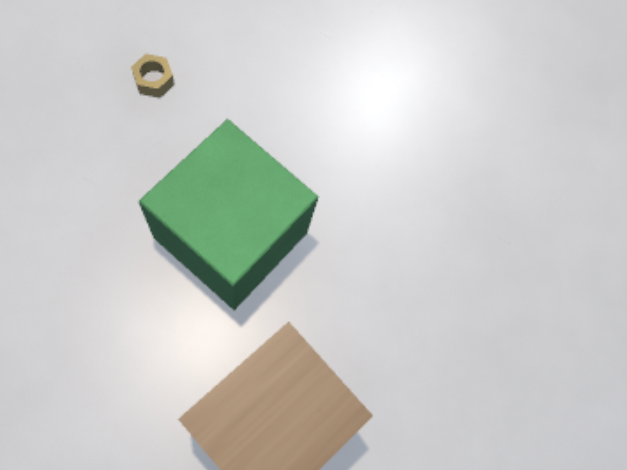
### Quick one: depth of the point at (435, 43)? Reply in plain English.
The point at (435, 43) sits 15.1 inches from the camera.

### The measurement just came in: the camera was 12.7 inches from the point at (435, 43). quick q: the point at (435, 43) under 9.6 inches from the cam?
no

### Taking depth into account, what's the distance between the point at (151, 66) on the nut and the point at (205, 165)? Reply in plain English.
The distance from the point at (151, 66) on the nut to the point at (205, 165) is 3.3 inches.

